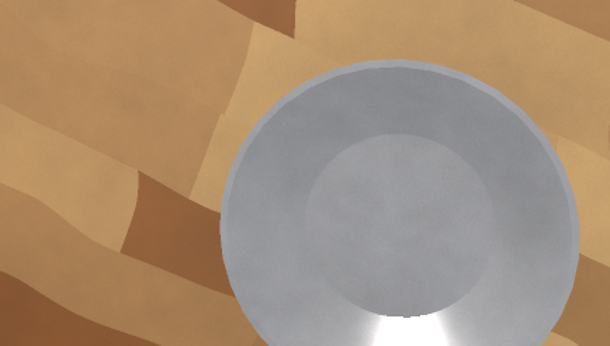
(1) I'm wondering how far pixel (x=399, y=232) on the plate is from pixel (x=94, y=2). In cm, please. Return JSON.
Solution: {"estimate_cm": 16.9}
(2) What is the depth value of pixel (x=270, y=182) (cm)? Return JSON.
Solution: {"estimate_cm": 35.2}
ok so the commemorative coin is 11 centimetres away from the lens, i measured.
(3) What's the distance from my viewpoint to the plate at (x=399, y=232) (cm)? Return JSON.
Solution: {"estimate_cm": 35.5}
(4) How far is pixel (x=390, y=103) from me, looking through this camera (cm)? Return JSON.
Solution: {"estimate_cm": 33.5}
